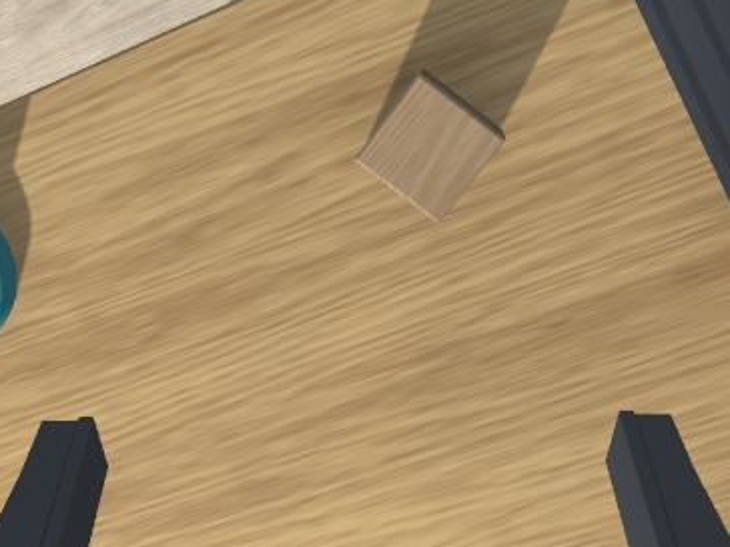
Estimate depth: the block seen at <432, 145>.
Roughly 39.1 cm from the viewpoint.
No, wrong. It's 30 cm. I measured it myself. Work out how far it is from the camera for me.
It's 30 cm, as stated.
